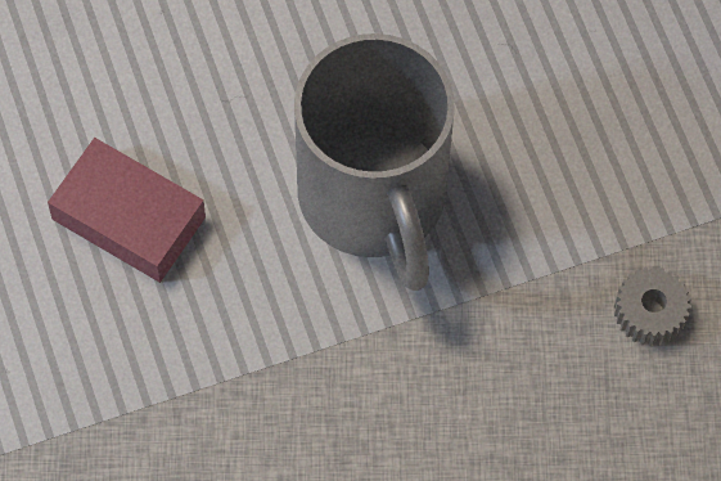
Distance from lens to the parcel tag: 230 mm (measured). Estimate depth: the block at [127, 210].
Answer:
roughly 1172 mm
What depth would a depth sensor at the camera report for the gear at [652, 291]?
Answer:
roughly 1169 mm
